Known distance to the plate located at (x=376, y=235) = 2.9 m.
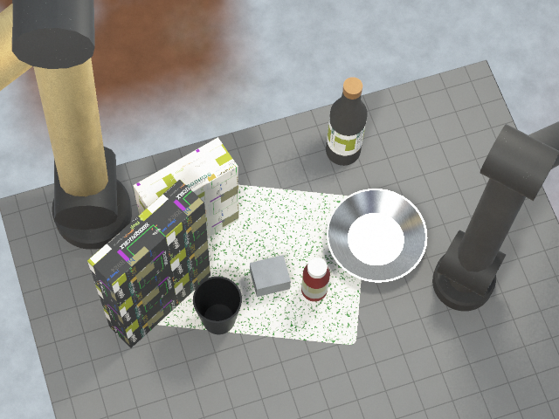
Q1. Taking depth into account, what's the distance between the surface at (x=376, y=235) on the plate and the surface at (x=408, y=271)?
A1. 0.12 m

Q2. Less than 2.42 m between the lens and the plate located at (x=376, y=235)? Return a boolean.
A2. false

